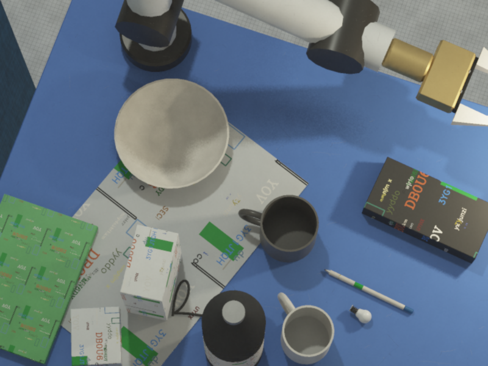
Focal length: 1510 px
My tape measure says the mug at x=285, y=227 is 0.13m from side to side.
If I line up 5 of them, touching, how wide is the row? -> 0.65m.
